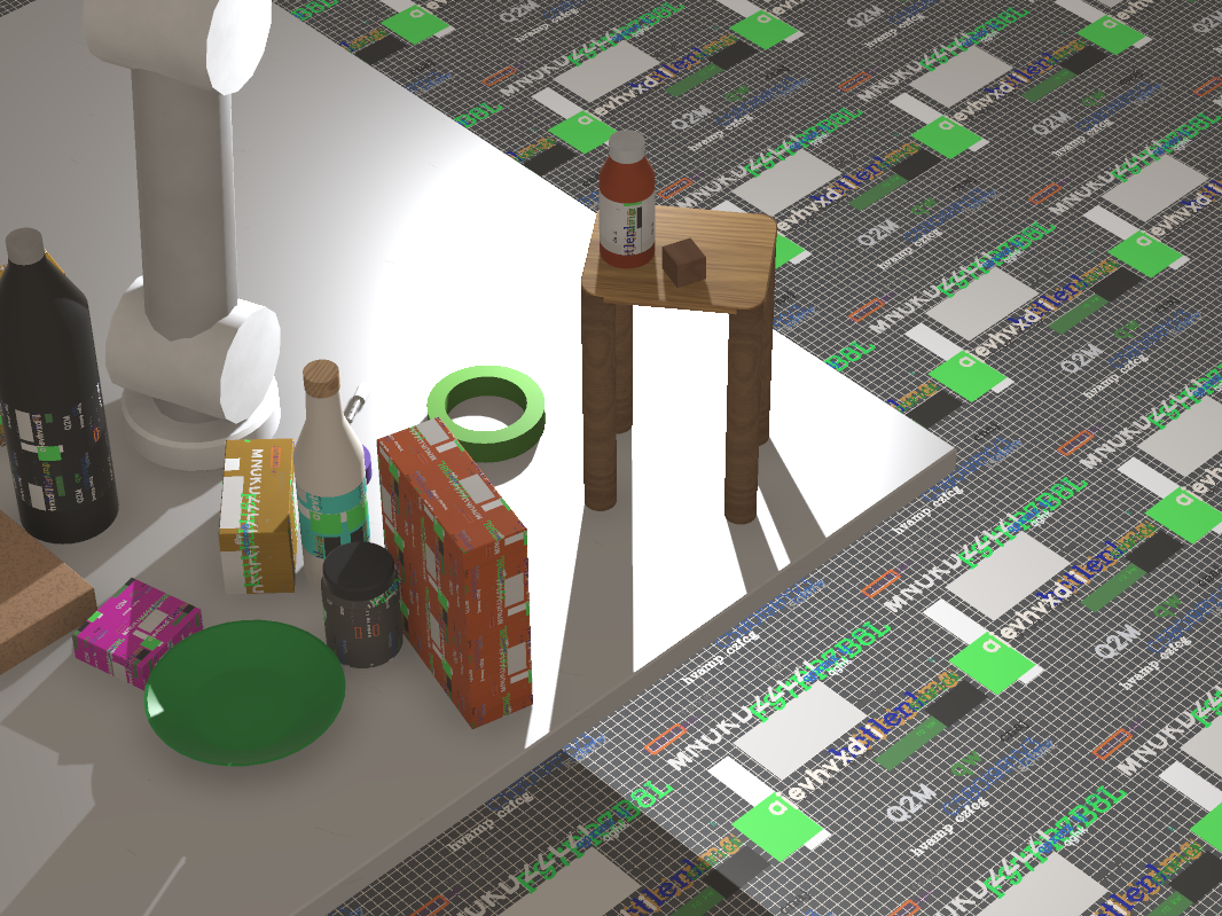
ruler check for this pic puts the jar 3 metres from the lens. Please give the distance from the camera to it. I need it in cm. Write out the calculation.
Distance from the camera = 300.0 cm (your figure)
So the depth is 300.0 cm.
